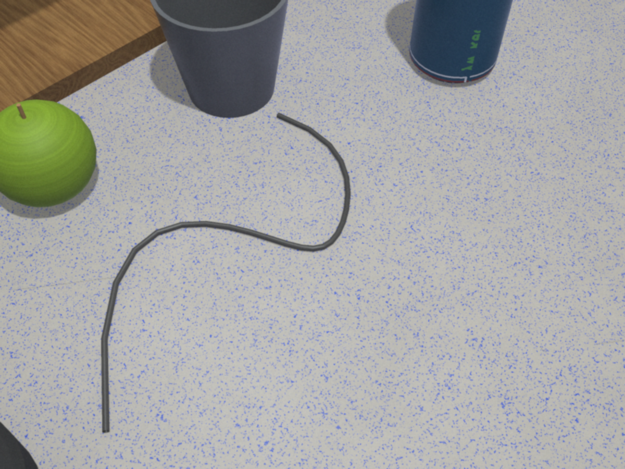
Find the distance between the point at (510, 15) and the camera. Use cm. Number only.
57.3
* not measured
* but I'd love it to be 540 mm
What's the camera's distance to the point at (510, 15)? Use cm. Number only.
57.3
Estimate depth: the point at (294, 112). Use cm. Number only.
50.6
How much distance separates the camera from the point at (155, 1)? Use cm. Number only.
44.4
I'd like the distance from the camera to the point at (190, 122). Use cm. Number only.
50
